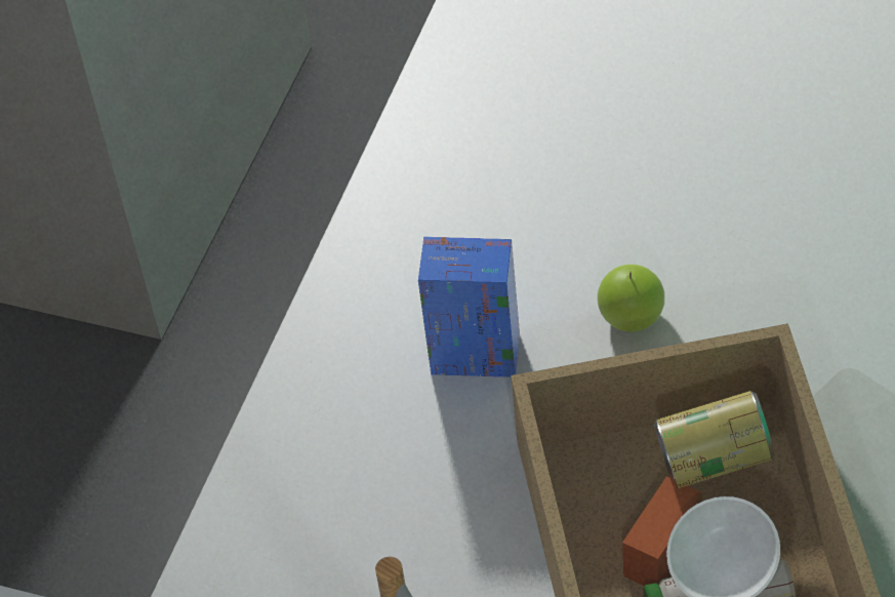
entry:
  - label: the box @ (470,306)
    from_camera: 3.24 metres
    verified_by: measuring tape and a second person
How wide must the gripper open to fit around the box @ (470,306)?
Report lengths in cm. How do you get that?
Depth: about 324.0 cm (given)
Endpoints: (421, 307), (517, 307)
Size in the image = 517 - 421 = 96 px
Focal length: about 2410 px
Physical size = depth * size in the image / focal length = 324.0 * 96 / 2410 = 12.9 cm
